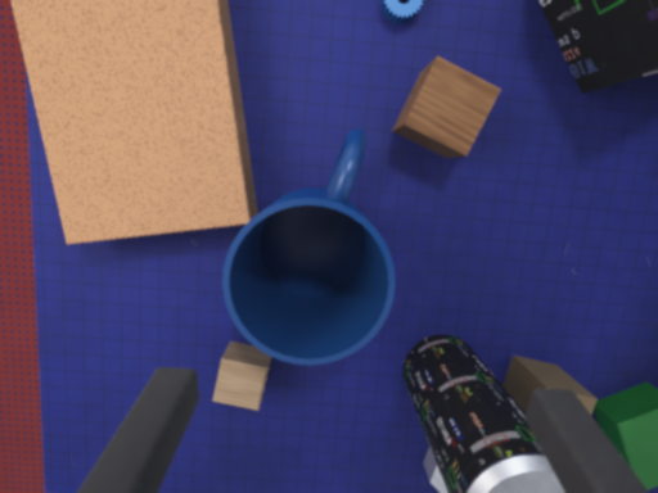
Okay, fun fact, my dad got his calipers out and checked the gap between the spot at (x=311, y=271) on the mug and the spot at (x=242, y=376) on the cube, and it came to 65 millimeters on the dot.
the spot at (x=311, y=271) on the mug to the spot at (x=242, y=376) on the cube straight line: 65 millimeters
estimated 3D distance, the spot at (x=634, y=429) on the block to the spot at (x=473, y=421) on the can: 133 millimeters
